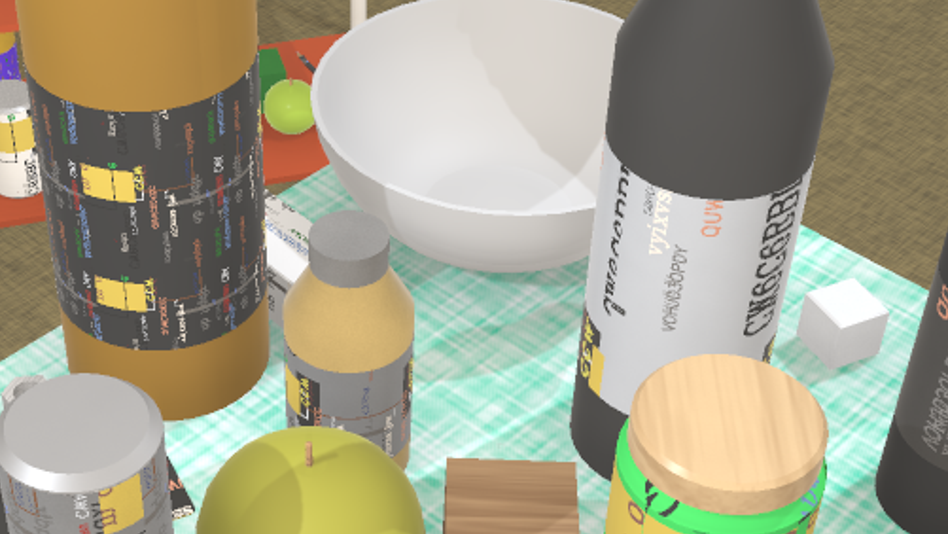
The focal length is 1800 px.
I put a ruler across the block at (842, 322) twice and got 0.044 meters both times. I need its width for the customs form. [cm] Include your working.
Physical size = 4.4 cm (as stated)
There's nothing to calculate: the width is 4.4 cm.
